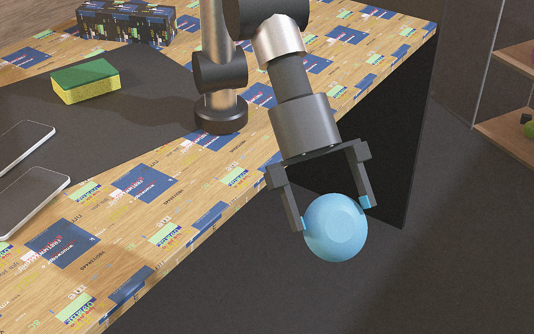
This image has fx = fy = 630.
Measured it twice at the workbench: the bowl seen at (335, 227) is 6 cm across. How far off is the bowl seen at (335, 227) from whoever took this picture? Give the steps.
True size ≈ 6.0 cm (given)
Opposite edges: (305, 225), (367, 229)
Size in the image = √((367 - 305)² + (229 - 225)²) = 62 px
Distance = focal length × true size / size in the image = 630 × 6.0 / 62 = 61.0 cm
